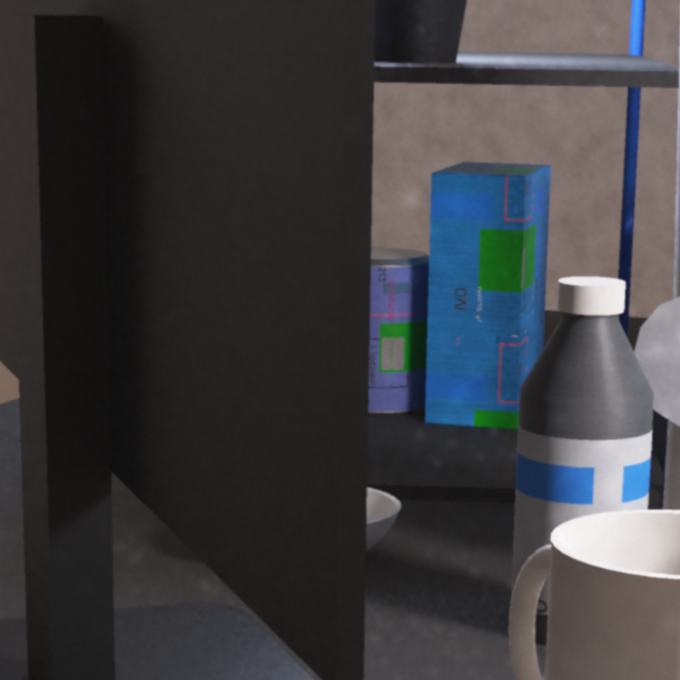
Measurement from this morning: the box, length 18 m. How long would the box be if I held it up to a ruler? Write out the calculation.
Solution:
18 m can't be right, so I'll go by the picture.
Depth ≈ 131.6 cm
Edge pixels: (480, 427), (491, 163)
Apparent size = √((491 - 480)² + (427 - 163)²) = 264 px
Focal length ≈ 1920 px
Actual size = depth · apparent size / focal length = 131.6 · 264 / 1920 = 18.1 cm
